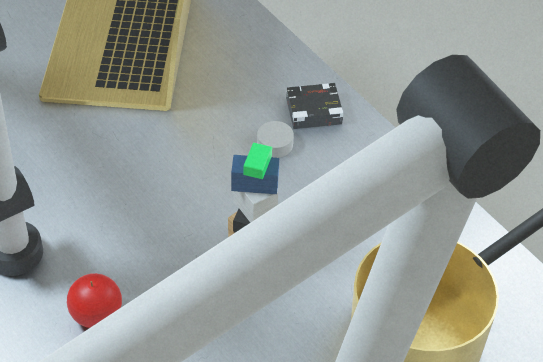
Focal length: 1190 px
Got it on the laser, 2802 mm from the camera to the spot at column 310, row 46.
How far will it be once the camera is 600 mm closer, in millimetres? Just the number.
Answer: 2202
